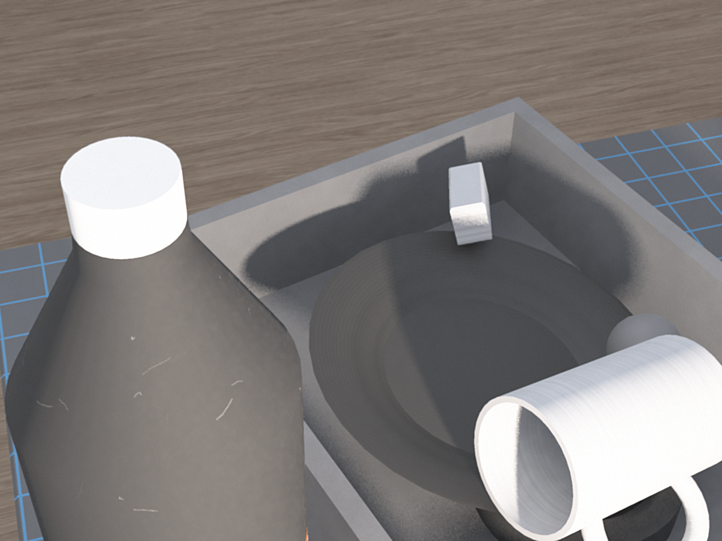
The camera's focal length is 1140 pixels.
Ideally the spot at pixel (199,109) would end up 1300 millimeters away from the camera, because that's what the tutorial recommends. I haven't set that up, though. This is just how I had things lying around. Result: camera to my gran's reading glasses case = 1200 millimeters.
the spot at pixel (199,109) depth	2364 millimeters
